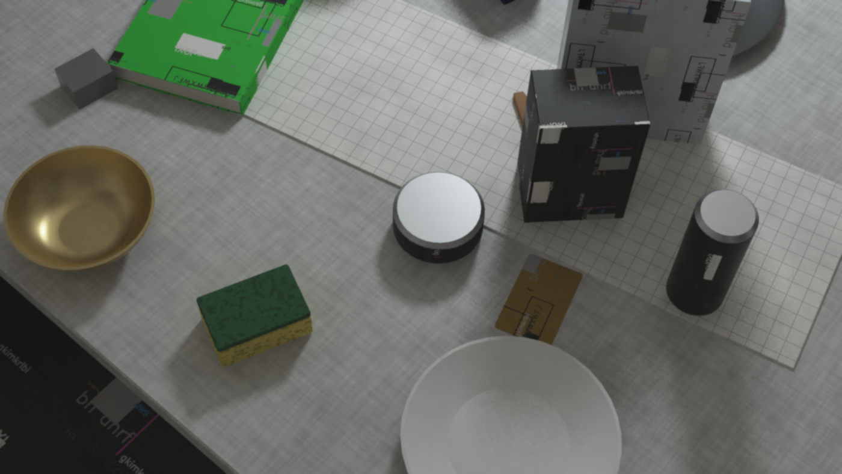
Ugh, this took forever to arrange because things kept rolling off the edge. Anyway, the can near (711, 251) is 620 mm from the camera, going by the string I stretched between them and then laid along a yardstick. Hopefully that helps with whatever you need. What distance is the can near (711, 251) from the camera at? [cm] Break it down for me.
Distance: about 62.0 cm (from the question)
So the depth is 62.0 cm.
